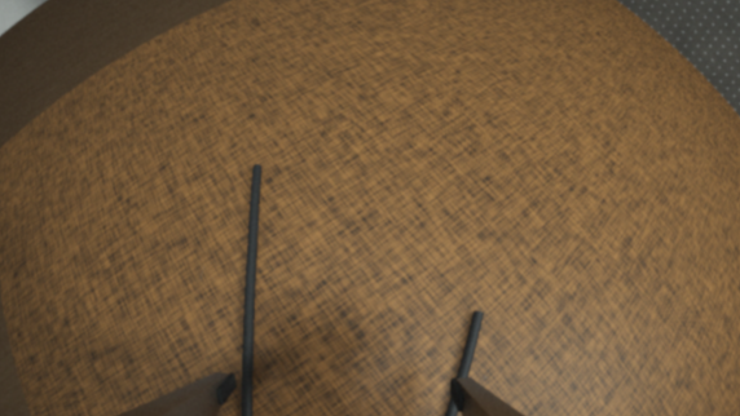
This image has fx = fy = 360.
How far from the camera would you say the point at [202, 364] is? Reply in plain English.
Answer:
The depth is 17.1 cm.
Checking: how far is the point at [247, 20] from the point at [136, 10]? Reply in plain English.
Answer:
It's about 250.4 cm.
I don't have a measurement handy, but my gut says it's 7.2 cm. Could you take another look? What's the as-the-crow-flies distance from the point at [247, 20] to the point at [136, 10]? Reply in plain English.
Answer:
The distance is about 250.4 cm.
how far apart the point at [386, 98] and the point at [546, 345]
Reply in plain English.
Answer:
It's about 20.4 cm.
